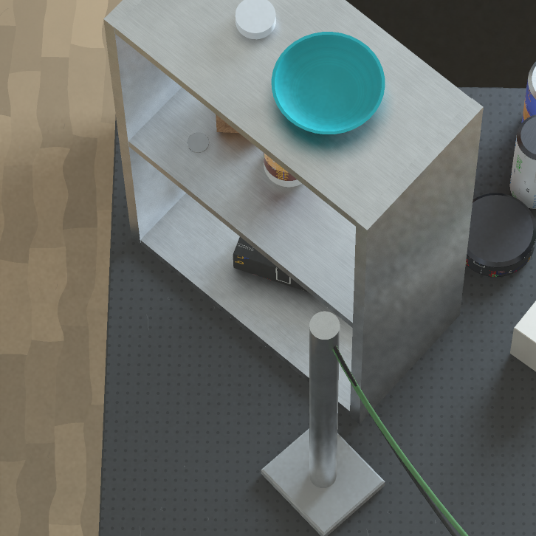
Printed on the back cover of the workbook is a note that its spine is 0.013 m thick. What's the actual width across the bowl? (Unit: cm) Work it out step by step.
Distance ≈ 302.3 cm
Edge pixels: (272, 83), (384, 83)
Apparent size = 384 - 272 = 112 px
Focal length ≈ 3340 px
Physical size = distance · apparent size / focal length = 302.3 · 112 / 3340 = 10.1 cm
